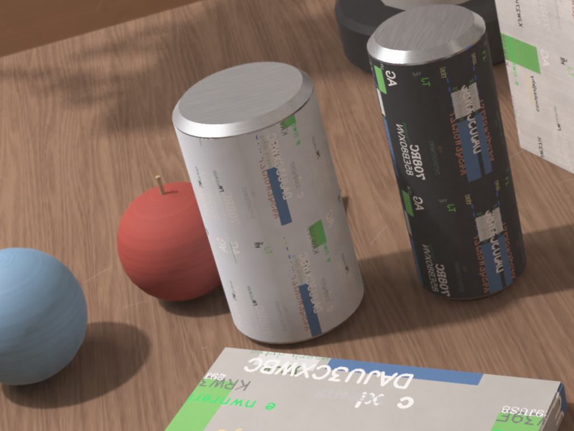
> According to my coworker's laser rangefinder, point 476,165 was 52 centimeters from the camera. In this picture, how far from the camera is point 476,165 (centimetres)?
52
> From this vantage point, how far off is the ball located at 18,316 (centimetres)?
53.9
